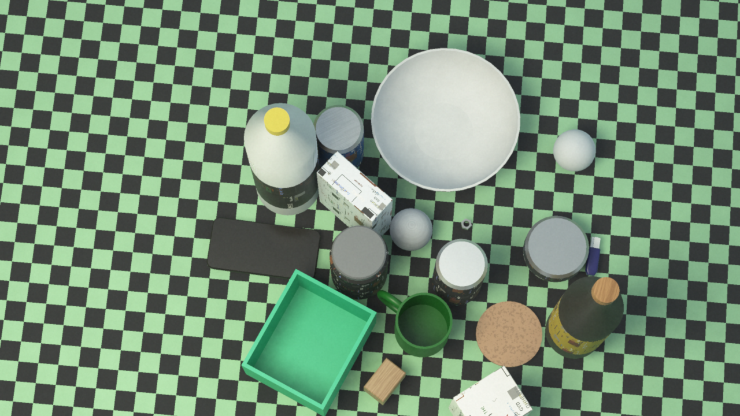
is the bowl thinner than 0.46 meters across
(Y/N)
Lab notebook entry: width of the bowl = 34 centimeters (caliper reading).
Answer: Y
